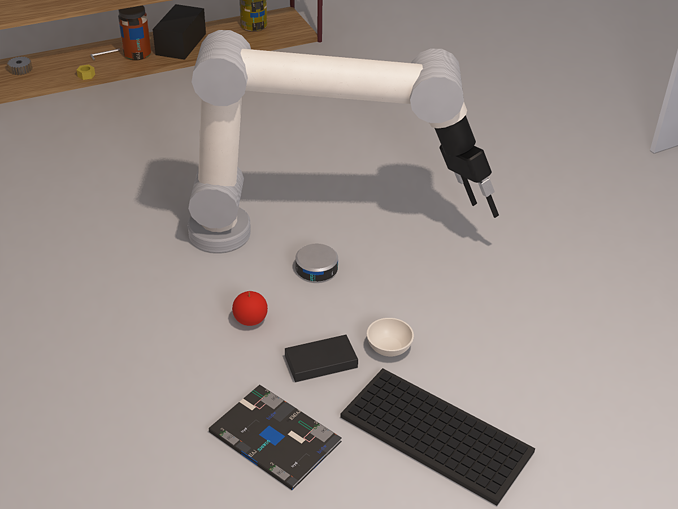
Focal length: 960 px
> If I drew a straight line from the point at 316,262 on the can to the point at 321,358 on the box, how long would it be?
0.25 meters.
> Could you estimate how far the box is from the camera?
1.71 meters.
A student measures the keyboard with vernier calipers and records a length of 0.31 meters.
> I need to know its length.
0.31 meters.
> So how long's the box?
0.12 meters.
